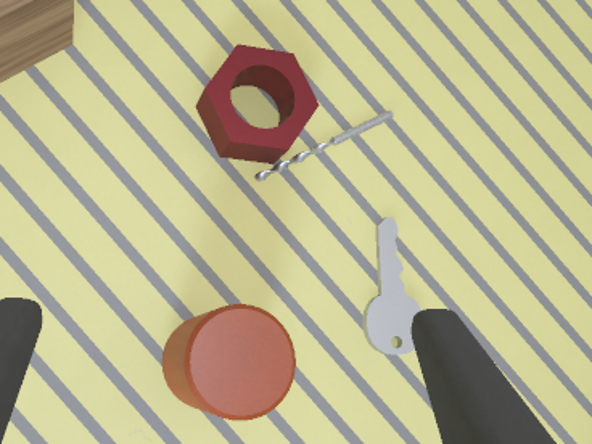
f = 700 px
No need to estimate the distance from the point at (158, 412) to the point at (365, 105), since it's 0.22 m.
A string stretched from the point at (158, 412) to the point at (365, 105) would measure 0.22 m.
